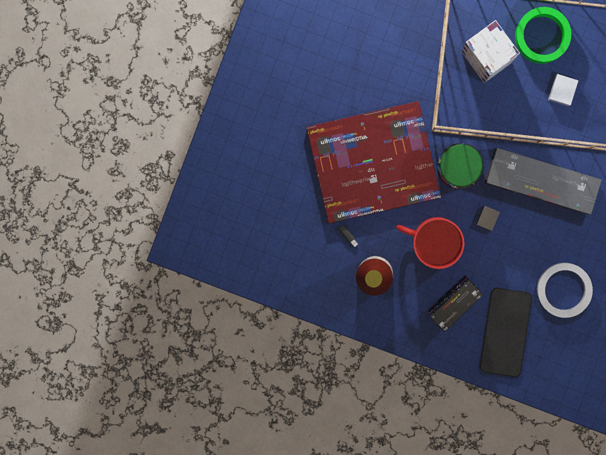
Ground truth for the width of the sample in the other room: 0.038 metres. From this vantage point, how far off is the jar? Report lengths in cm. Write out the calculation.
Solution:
True size: about 8.1 cm
Edges: (444, 150), (476, 181)
Apparent size = sqrt((476 - 444)^2 + (181 - 150)^2) = 45 px
Focal length: about 1570 px
Distance from the camera = focal length * true size / apparent size = 1570 * 8.1 / 45 = 282.6 cm
